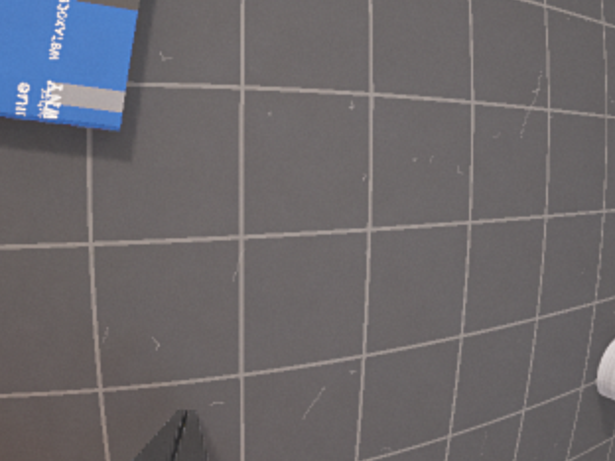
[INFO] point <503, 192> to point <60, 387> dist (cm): 16.9
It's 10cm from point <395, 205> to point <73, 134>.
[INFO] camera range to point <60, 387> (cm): 14.1
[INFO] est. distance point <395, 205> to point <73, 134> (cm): 10
